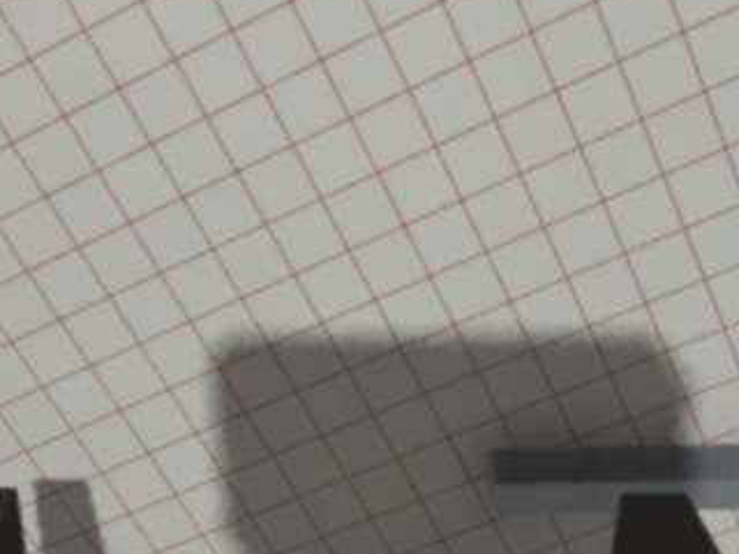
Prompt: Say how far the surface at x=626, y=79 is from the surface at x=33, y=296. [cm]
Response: 8.3 centimetres

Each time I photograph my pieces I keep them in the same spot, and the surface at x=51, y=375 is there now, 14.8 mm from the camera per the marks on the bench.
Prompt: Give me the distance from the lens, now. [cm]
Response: I think there's been a mix-up: it looks like 14.8 centimetres, not 14.8 mm.

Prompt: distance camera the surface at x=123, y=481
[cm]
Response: 15.5 centimetres

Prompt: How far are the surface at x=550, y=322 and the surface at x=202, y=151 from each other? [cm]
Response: 5.2 centimetres

